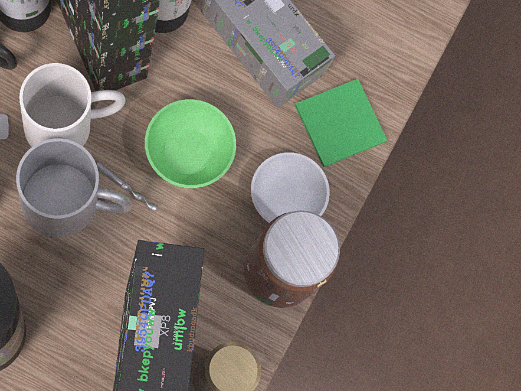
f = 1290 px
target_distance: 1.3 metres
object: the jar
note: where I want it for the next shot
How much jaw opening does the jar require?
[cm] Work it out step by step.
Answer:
Distance from the camera: about 122.5 cm
Endpoints: (263, 231), (319, 286)
Size in the image = sqrt((319 - 263)^2 + (286 - 231)^2) = 78 px
Actual size = distance from the camera * size in the image / focal length = 122.5 * 78 / 1290 = 7.4 cm
